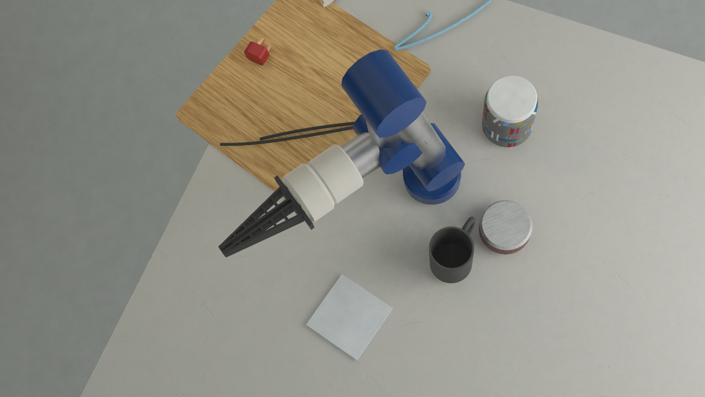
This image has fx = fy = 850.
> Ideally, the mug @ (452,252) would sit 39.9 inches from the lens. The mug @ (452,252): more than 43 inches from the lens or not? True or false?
True
